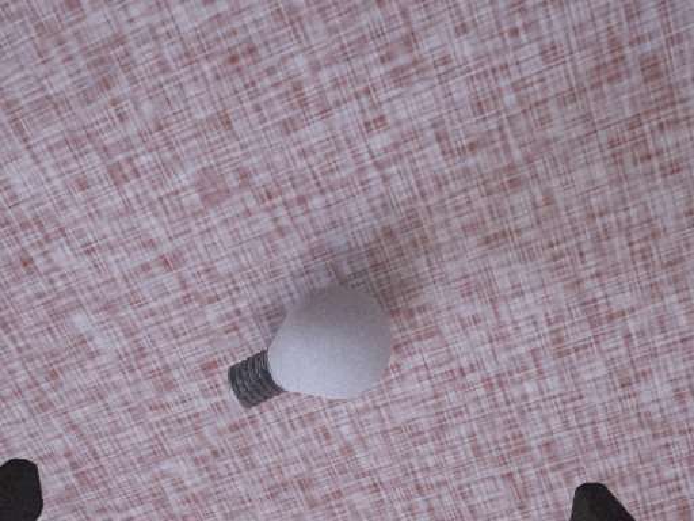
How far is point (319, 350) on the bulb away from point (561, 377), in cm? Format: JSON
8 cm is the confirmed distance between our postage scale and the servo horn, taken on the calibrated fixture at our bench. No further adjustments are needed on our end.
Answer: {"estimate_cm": 10.1}
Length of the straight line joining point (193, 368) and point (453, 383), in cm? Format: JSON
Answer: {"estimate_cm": 10.3}
